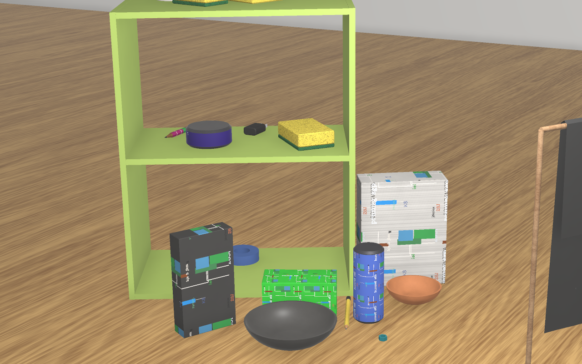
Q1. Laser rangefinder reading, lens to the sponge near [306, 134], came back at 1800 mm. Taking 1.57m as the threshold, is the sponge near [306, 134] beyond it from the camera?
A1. yes

